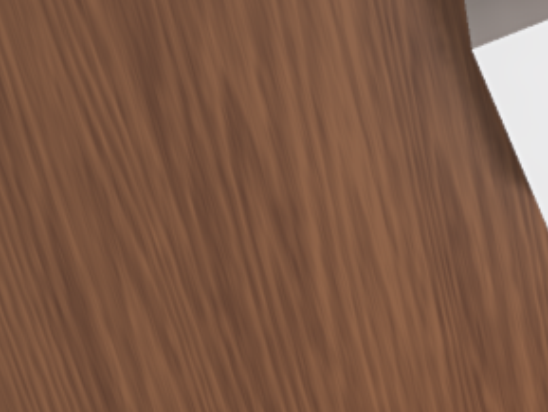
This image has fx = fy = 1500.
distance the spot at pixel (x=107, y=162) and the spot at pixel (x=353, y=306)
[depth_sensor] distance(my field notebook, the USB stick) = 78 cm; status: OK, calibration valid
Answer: about 8.3 cm
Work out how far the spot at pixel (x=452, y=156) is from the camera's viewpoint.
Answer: about 41.3 cm
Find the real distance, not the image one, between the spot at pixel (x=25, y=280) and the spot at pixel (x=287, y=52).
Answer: about 10.5 cm
